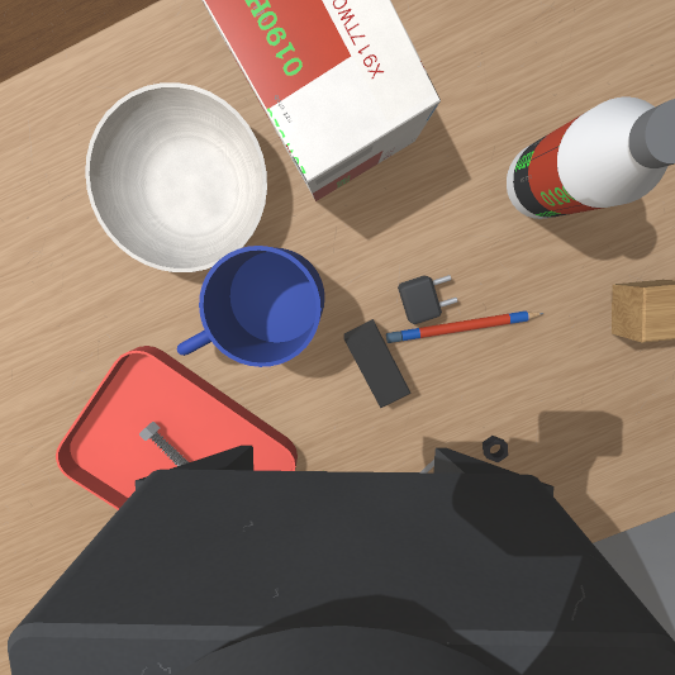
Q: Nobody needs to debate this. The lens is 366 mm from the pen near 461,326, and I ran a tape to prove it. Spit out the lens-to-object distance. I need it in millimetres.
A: 366 mm.
